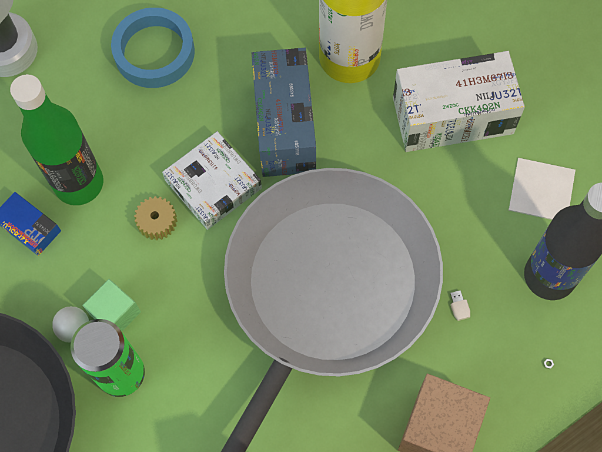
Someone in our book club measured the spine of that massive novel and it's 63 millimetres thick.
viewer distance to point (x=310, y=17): 1277 millimetres
